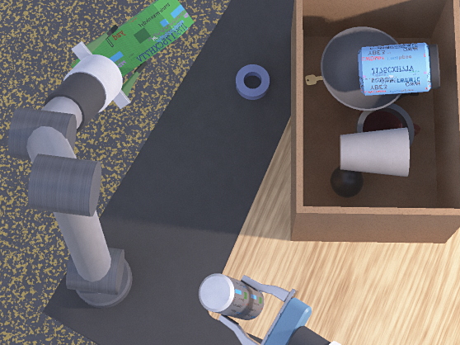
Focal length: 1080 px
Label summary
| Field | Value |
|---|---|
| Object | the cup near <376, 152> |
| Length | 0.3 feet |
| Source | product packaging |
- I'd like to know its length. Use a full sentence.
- The longest visible dimension of the cup near <376, 152> is 0.3 feet.
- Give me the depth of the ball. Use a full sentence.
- The z-distance from the camera to the ball is 5.1 feet.
